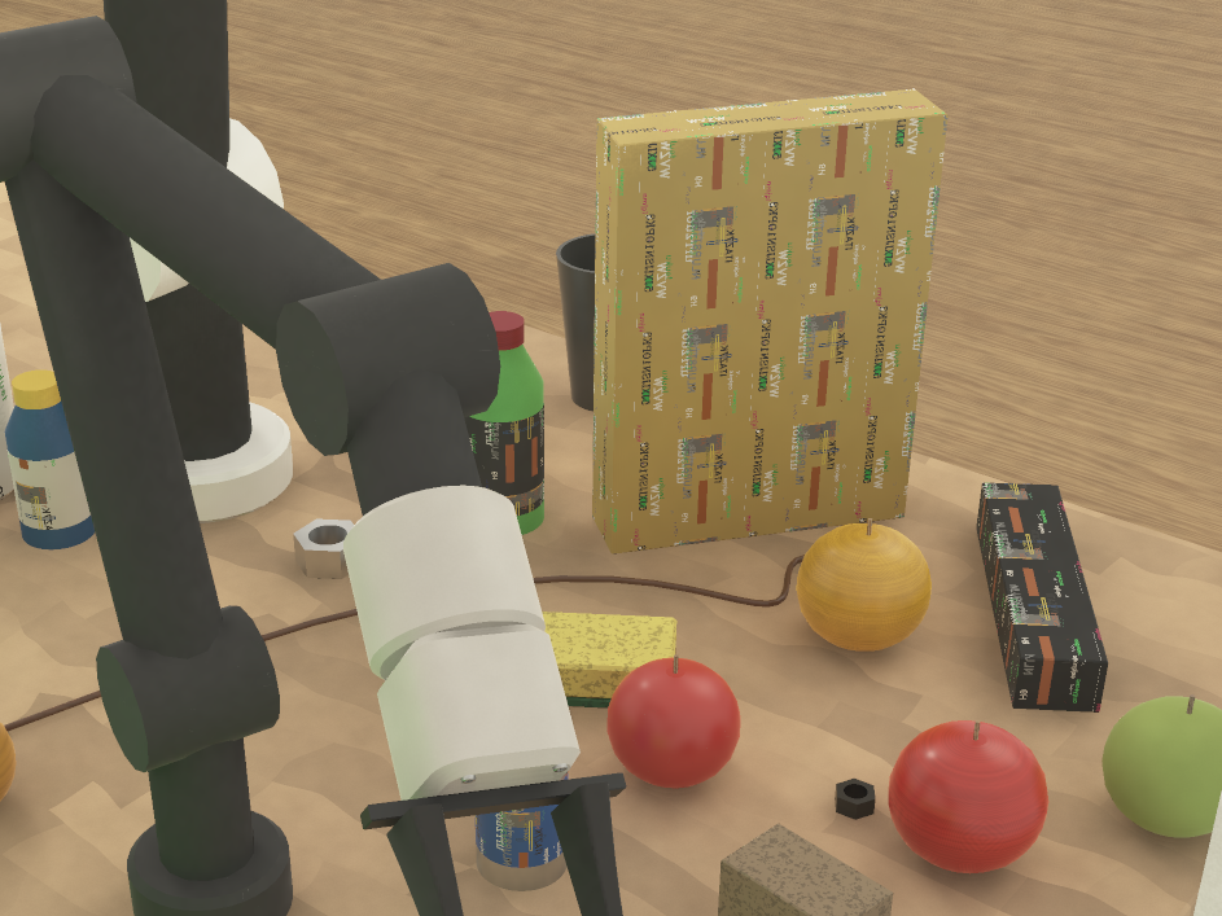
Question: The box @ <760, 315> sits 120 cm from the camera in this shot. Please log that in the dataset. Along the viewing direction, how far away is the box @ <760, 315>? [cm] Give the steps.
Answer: Distance ≈ 120.0 cm (your figure)
Answer: 120.0 cm
